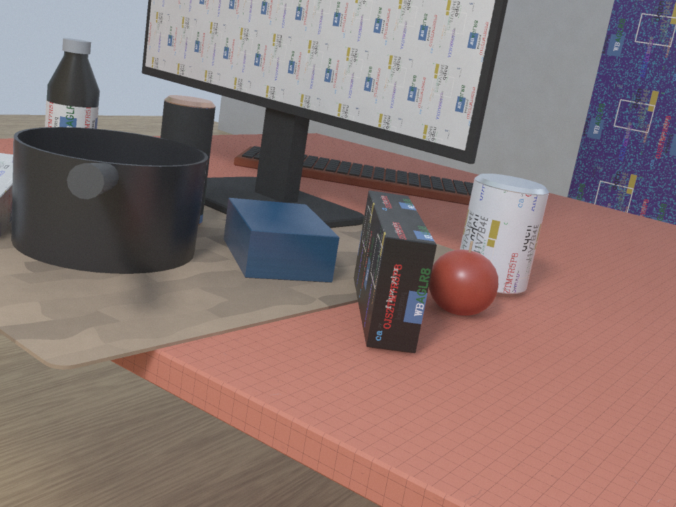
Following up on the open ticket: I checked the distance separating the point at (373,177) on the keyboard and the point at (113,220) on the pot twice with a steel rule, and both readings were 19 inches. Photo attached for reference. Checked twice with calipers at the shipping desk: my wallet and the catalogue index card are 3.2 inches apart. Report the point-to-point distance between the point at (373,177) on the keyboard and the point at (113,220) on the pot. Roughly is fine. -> 19 inches
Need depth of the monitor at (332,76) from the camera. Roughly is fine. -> approx. 27 inches
